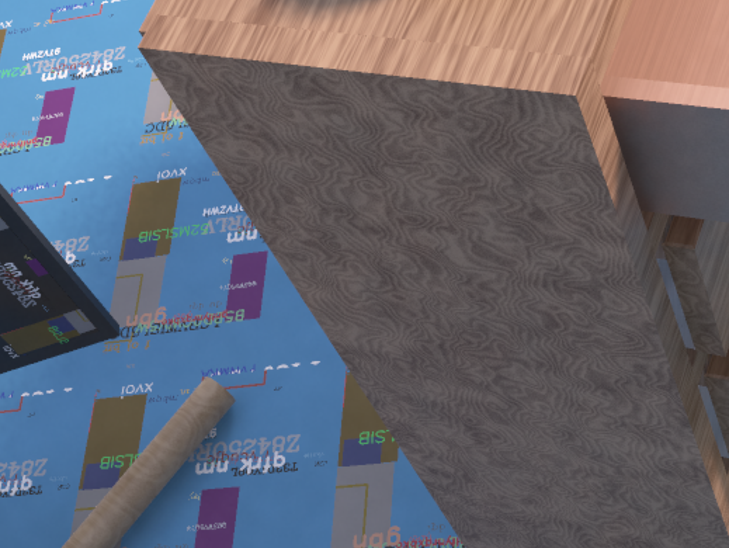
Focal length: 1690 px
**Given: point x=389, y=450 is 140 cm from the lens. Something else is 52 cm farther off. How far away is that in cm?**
It works out to 192 cm.

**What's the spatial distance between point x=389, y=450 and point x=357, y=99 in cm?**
I get 70 cm.

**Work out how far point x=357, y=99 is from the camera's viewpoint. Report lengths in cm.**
74 cm.

